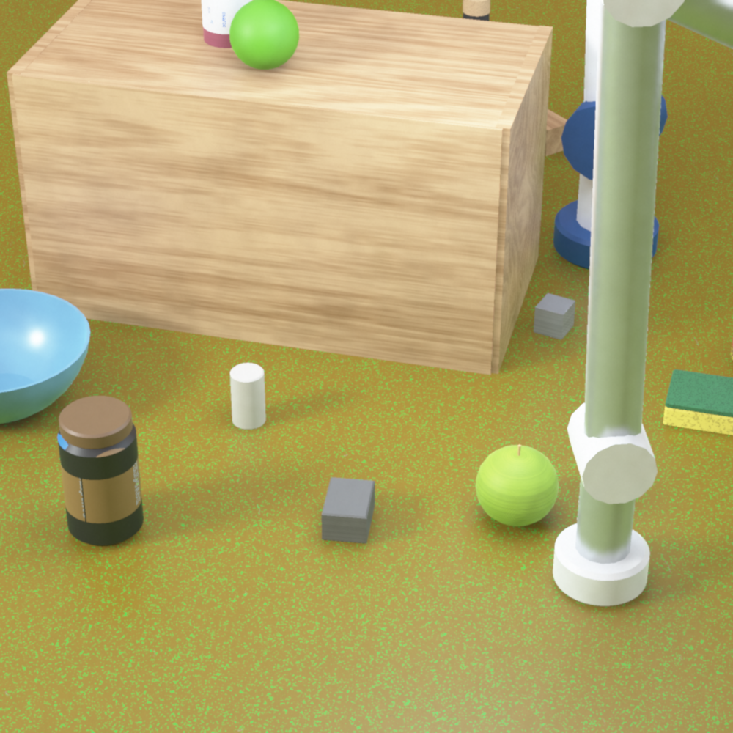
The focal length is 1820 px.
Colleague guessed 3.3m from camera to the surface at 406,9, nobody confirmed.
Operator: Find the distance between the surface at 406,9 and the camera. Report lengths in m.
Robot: 2.56m
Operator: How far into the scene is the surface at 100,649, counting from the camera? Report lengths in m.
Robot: 1.47m
